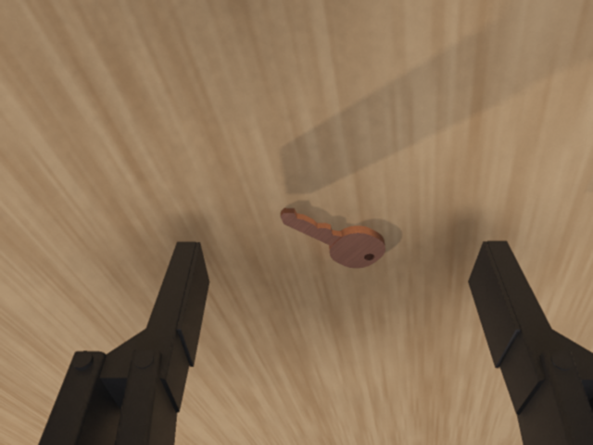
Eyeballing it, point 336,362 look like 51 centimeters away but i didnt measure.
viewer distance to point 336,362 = 24.3 centimeters
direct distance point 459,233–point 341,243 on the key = 4.3 centimeters
